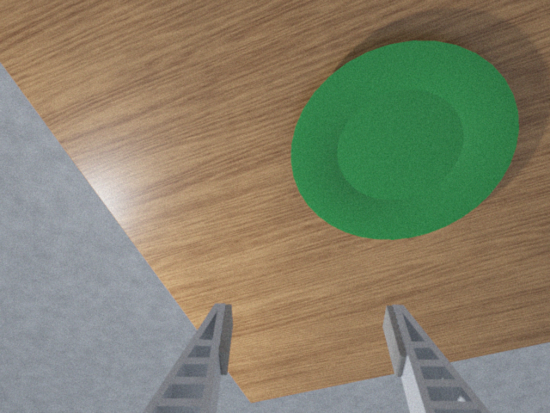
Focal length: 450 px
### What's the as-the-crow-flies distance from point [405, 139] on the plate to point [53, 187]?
about 1442 millimetres

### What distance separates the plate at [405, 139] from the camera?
about 405 millimetres

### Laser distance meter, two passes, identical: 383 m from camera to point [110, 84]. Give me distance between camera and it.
About 383 millimetres, going by the photo. Is 383 m a typo?

